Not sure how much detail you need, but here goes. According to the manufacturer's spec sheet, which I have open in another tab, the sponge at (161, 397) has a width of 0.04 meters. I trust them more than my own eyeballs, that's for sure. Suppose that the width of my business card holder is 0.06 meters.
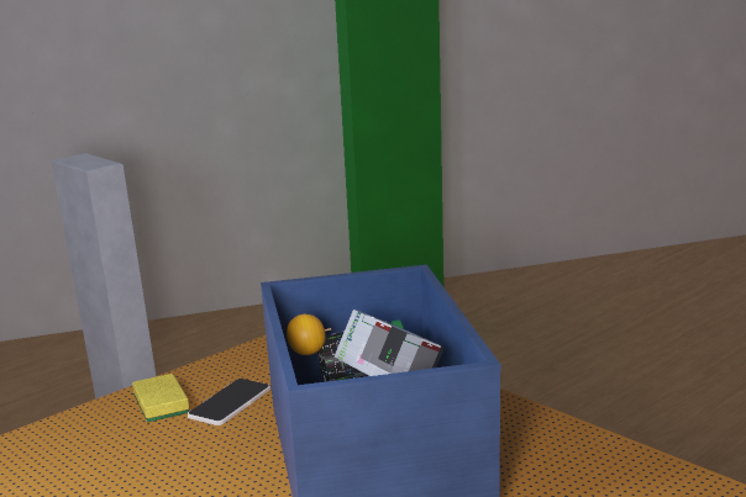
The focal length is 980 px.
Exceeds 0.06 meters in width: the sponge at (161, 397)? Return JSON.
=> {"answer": false}
